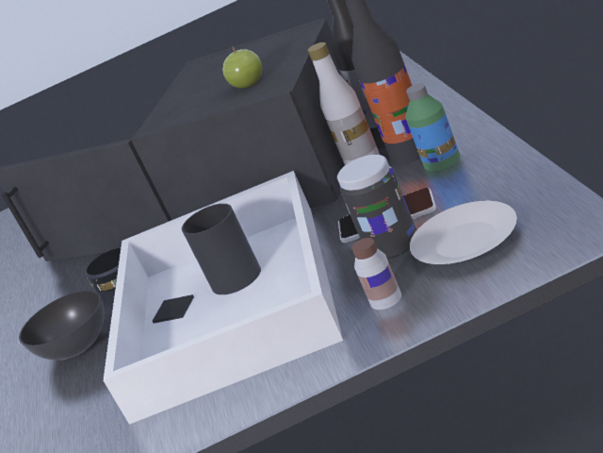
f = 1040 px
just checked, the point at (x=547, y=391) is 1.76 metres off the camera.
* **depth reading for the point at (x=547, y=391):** 1.76 metres.
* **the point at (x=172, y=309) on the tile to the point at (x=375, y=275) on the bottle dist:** 0.31 metres.
